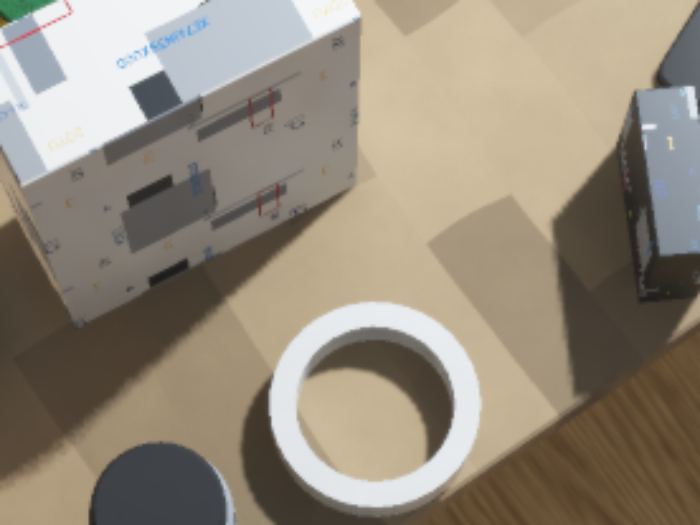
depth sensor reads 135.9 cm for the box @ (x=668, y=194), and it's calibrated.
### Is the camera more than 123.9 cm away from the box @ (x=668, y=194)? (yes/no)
Yes

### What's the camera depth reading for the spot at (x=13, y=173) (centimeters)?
118.3 cm

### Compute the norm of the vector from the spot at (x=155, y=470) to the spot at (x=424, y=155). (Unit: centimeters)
30.7 cm

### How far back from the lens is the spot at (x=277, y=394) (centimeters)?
138.8 cm

